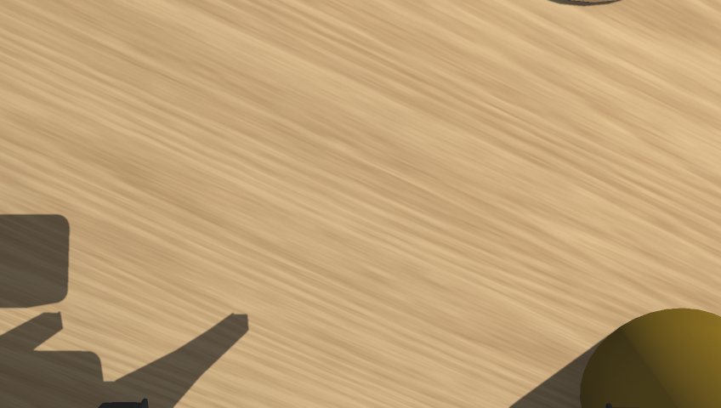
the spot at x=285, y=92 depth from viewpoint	0.25m.
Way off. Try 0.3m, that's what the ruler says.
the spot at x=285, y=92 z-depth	0.3m.
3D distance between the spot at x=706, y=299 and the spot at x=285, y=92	0.24m.
